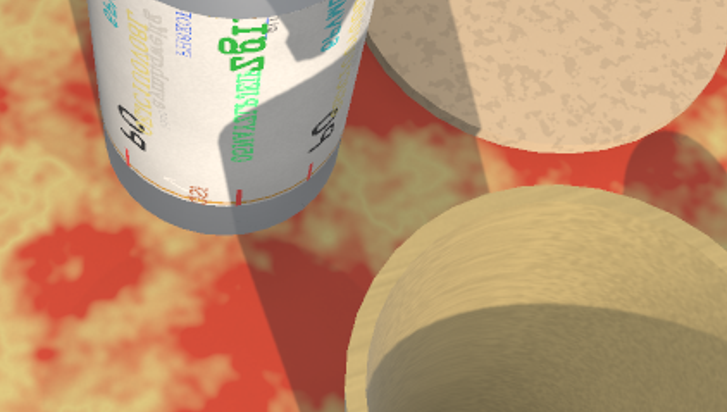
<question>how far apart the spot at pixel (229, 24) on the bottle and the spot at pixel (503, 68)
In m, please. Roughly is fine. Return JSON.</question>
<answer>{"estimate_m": 0.11}</answer>
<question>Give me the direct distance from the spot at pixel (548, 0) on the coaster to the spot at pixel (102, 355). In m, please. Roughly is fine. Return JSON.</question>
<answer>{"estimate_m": 0.15}</answer>
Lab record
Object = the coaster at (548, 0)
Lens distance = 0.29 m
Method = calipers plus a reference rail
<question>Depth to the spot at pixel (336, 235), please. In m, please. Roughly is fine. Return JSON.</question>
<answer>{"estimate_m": 0.26}</answer>
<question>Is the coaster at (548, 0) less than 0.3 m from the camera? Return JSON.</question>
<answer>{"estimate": true}</answer>
